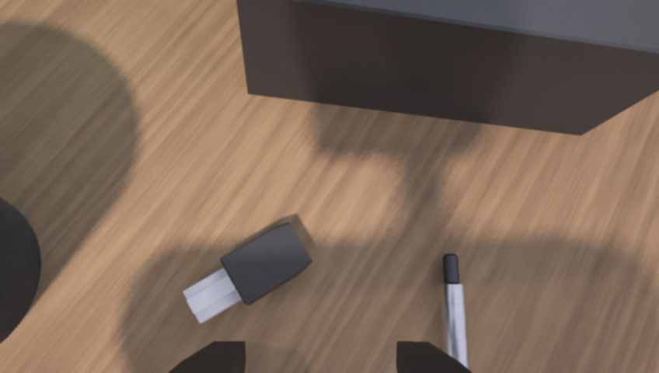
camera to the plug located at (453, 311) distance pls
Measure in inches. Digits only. 6.1
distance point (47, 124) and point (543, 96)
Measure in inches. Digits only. 7.1
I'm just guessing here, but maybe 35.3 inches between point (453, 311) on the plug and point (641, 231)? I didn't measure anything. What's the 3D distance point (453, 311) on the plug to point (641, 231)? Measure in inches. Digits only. 3.5
